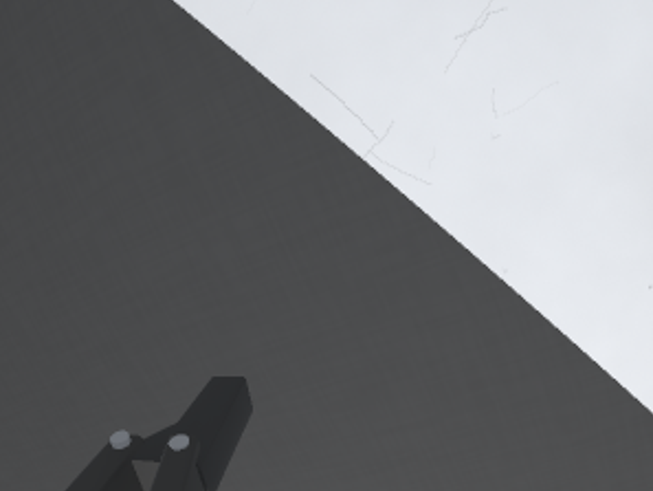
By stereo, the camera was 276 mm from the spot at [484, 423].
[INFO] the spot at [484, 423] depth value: 276 mm
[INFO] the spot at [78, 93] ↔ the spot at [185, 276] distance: 103 mm
